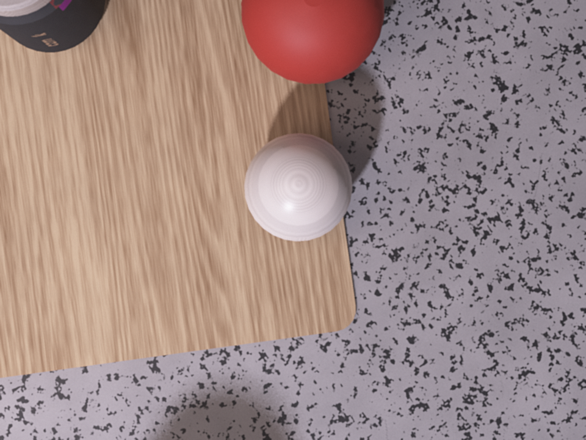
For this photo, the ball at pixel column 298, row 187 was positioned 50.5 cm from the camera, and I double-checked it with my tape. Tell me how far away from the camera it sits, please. 50.5 cm
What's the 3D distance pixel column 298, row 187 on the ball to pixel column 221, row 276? 8.4 cm
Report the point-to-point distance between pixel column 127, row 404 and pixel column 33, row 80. 18.5 cm
